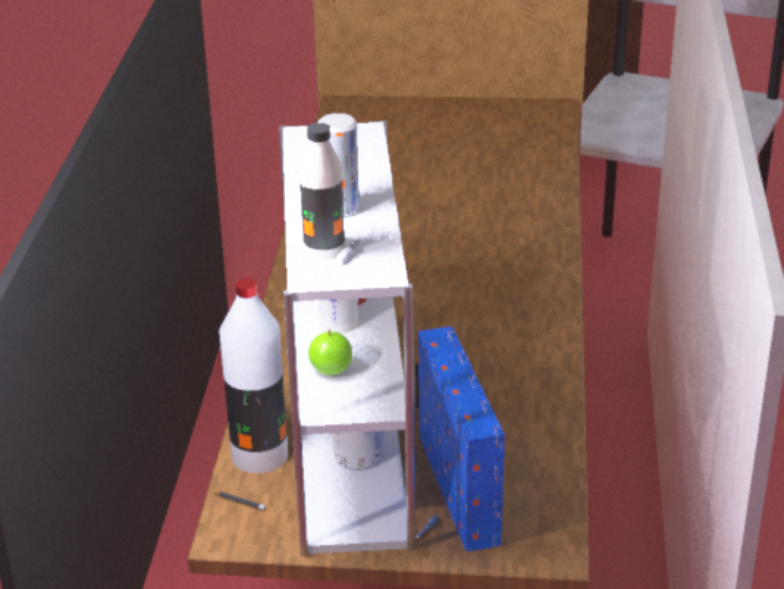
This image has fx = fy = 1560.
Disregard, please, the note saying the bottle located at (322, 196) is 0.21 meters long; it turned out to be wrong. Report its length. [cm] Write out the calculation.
Depth ≈ 199.5 cm
Opposite edges: (318, 124), (325, 259)
Size in the image = sqrt((325 - 318)^2 + (259 - 124)^2) = 135 px
Physical size = depth * size in the image / focal length = 199.5 * 135 / 1560 = 17.3 cm
